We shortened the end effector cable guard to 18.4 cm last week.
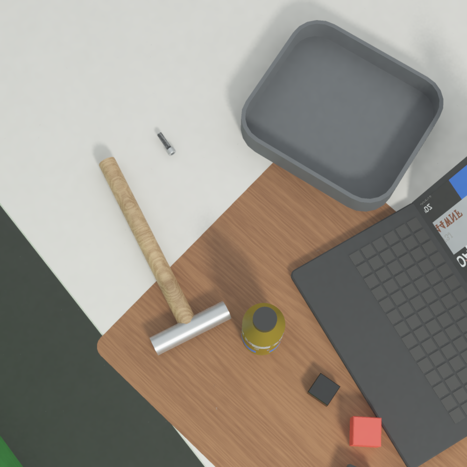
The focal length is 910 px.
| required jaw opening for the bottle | 5.3 cm. |
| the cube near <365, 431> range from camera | 116.5 cm. |
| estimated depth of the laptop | 123 cm. |
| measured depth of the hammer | 123.2 cm. |
